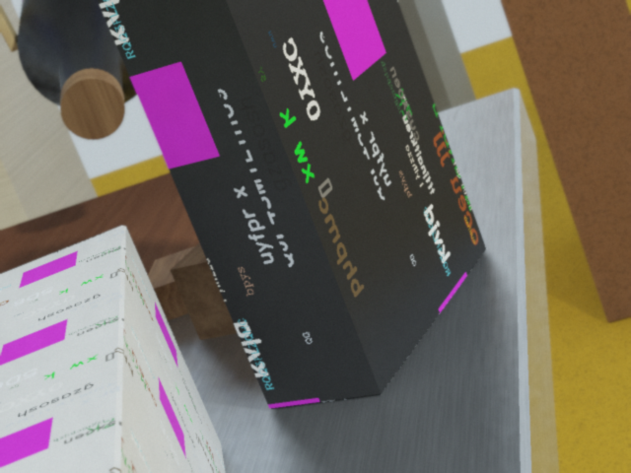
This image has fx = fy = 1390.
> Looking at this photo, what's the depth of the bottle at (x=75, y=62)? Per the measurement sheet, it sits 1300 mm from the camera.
You said it's 1300 mm.
